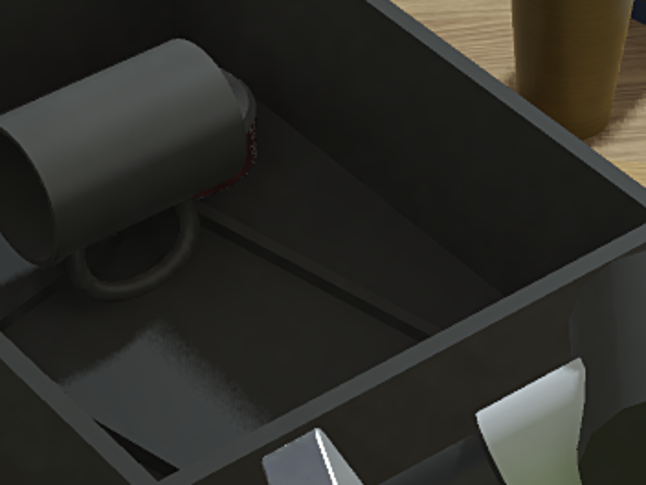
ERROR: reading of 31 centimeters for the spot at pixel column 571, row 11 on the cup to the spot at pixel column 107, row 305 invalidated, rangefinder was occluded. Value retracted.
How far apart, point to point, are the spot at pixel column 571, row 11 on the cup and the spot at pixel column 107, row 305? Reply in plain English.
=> Close to 28.3 centimeters.
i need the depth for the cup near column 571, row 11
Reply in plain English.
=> I'd estimate 153.9 centimeters.
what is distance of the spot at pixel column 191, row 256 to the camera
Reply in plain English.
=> Roughly 152 centimeters.
